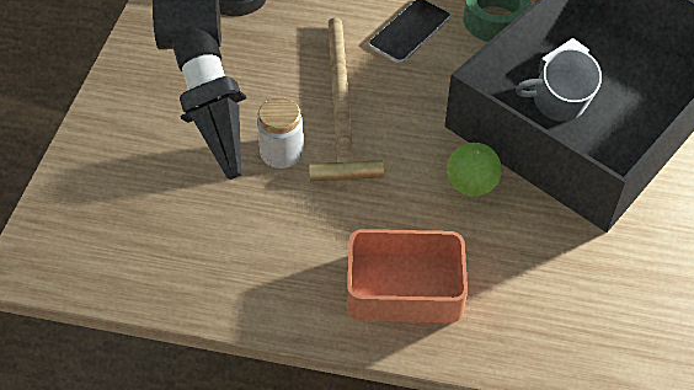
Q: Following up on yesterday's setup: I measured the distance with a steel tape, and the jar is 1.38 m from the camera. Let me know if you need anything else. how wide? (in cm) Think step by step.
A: Depth ≈ 138.0 cm, as given
Edges: (259, 134), (302, 131)
Apparent size = sqrt((302 - 259)^2 + (134 - 131)^2) = 43 px
Focal length ≈ 940 px
Physical size = depth * apparent size / focal length = 138.0 * 43 / 940 = 6.3 cm
